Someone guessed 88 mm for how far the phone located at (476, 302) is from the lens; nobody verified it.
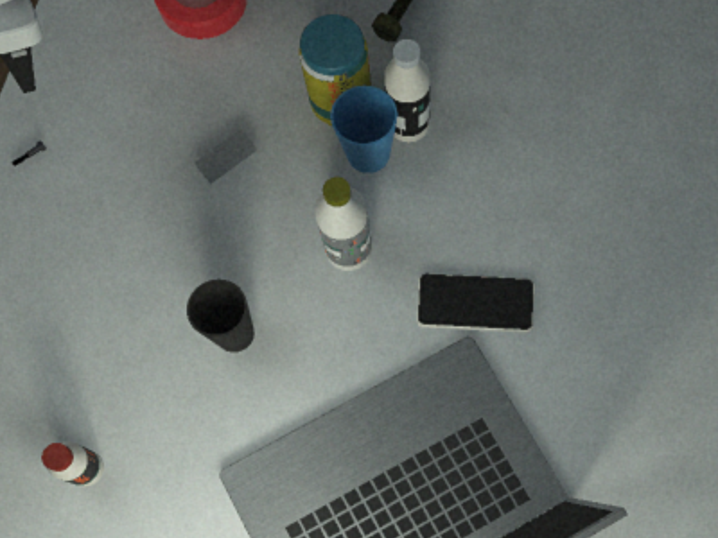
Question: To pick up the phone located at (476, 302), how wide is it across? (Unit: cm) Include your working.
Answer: Distance from the camera ~ 113.7 cm
Edge pixels: (474, 328), (477, 276)
Span in the image = sqrt((477 - 474)**2 + (328 - 276)**2) = 52 px
Focal length ~ 920 px
Real span = distance from the camera * span in the image / focal length = 113.7 * 52 / 920 = 6.4 cm
